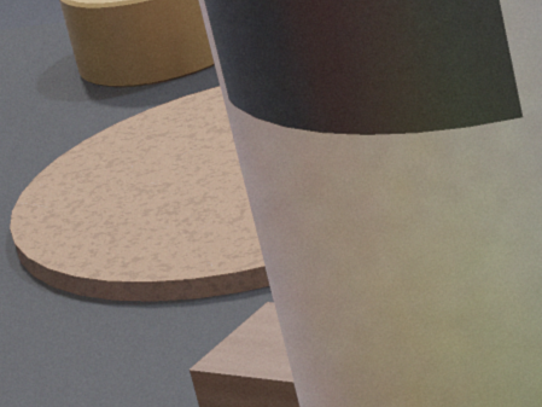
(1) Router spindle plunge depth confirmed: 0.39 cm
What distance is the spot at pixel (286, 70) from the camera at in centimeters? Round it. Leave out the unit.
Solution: 28
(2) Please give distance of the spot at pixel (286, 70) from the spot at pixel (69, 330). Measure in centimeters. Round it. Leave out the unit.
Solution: 17
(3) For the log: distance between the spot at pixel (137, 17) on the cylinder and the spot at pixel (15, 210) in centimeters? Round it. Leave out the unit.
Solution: 7
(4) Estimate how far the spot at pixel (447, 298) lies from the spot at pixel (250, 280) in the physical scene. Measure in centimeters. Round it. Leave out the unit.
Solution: 16
